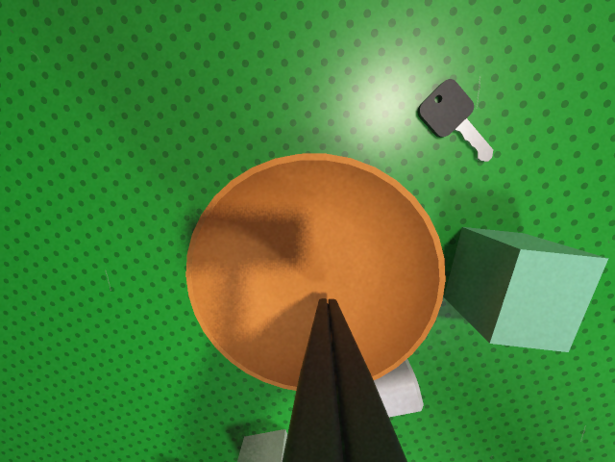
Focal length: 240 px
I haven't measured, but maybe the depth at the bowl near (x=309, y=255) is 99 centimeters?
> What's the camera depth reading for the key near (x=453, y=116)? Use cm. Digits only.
13.1
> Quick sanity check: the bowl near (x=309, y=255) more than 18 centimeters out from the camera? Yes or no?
no
